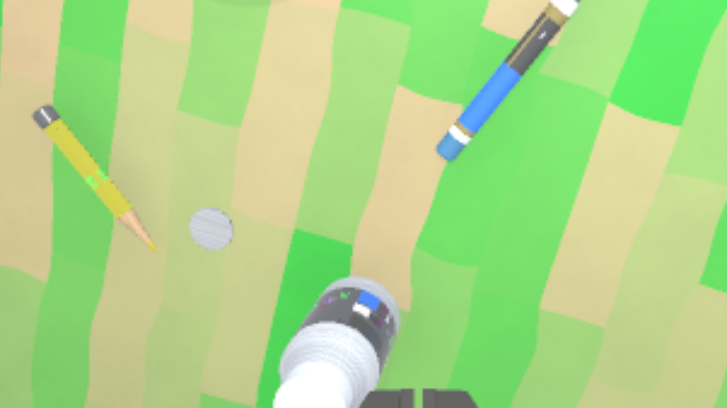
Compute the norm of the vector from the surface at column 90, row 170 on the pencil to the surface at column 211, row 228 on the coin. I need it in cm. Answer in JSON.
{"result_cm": 6.5}
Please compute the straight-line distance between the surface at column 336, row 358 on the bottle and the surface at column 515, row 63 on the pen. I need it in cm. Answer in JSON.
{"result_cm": 14.9}
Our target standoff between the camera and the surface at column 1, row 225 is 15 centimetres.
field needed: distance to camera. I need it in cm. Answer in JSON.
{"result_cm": 46.1}
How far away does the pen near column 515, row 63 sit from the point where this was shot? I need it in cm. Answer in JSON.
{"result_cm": 37.1}
